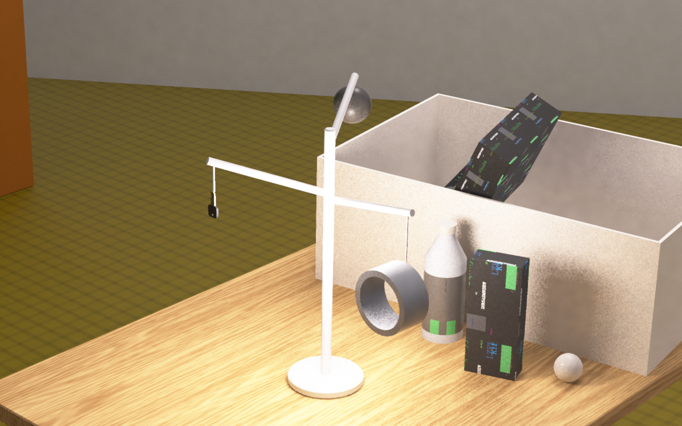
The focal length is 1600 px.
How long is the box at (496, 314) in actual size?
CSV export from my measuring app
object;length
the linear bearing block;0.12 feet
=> Approximately 0.6 feet
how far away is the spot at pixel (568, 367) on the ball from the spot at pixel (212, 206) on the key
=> Approximately 1.9 feet
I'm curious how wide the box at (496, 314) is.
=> Approximately 0.3 feet
